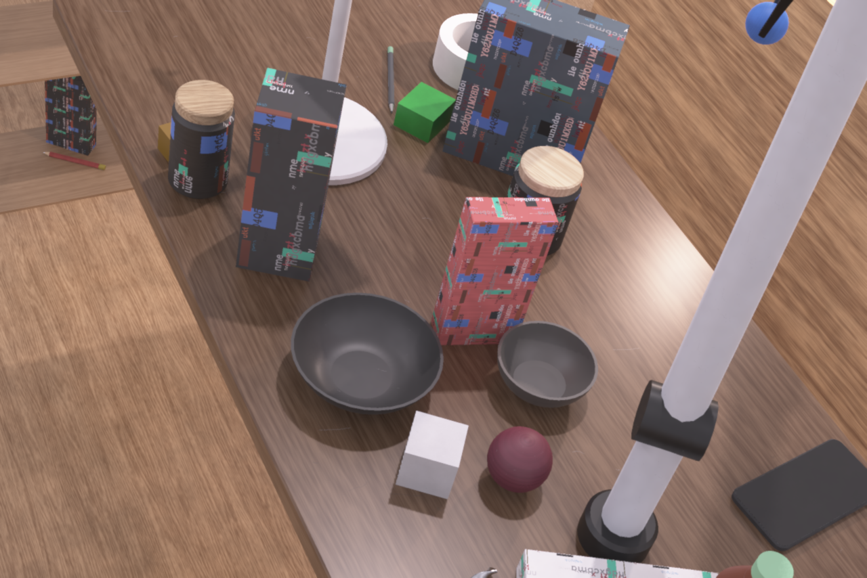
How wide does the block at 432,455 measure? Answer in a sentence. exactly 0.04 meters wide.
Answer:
Edge to edge, the block at 432,455 spans 0.04 meters.
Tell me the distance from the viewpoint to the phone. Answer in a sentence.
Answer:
Along the camera's viewing axis, the phone is 1.03 meters out.
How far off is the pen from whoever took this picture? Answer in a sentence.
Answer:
The camera is separated from the pen by 1.3 meters.
